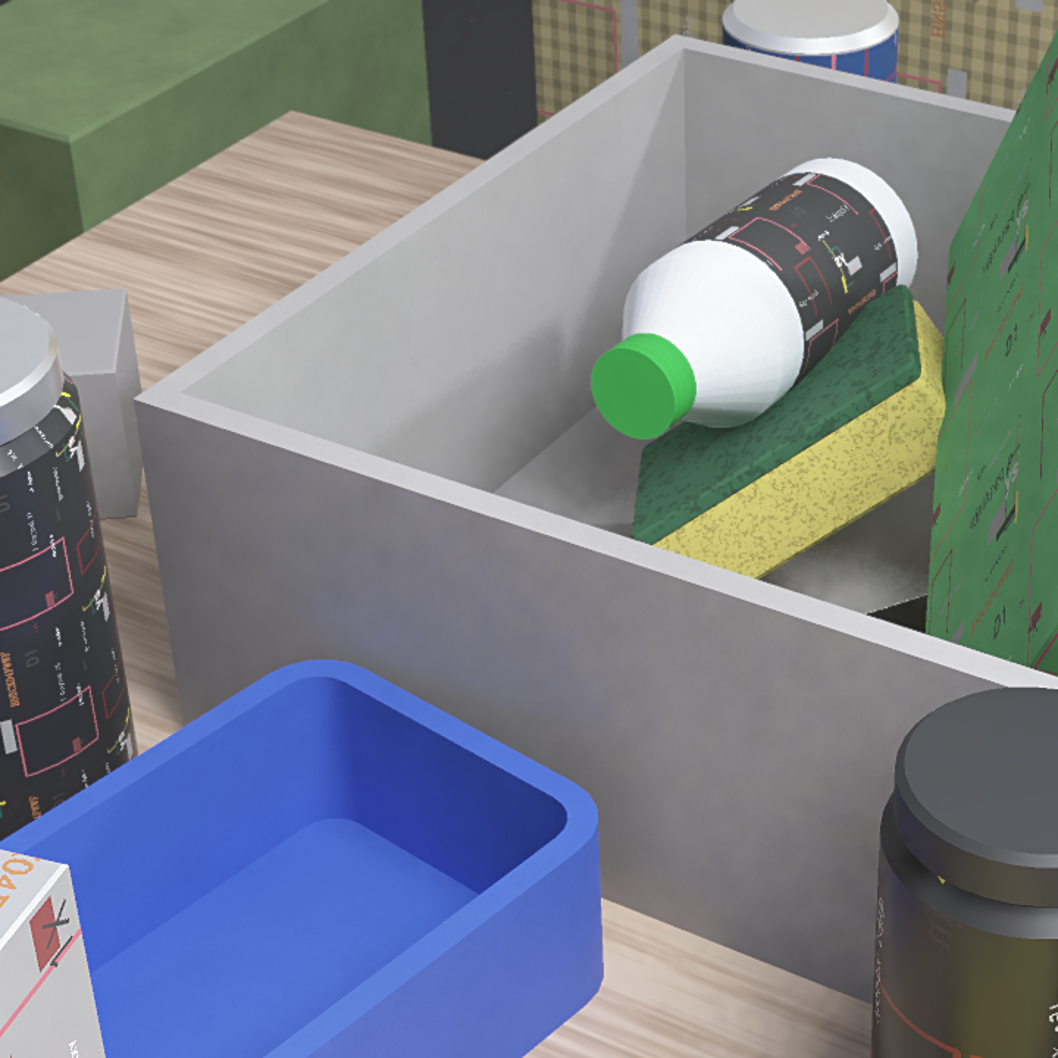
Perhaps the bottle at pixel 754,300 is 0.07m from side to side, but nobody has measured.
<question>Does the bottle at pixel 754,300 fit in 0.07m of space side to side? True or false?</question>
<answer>true</answer>
